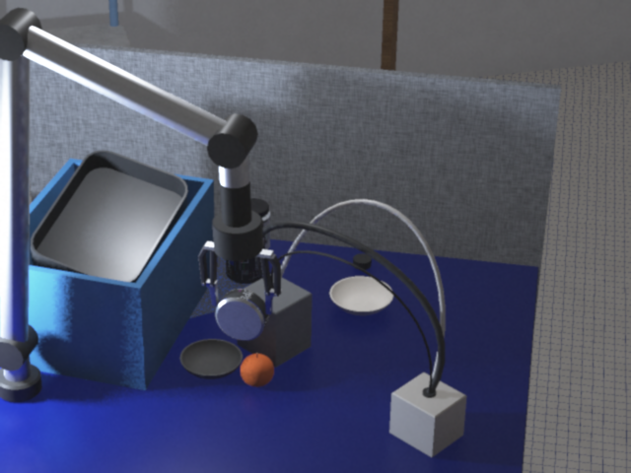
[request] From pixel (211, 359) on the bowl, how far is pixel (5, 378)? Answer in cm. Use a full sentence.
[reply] As the crow flies, pixel (211, 359) on the bowl to pixel (5, 378) is 38 cm.
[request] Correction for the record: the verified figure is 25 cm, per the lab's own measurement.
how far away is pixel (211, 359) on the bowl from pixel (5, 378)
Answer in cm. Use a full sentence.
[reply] A string stretched from pixel (211, 359) on the bowl to pixel (5, 378) would measure 25 cm.
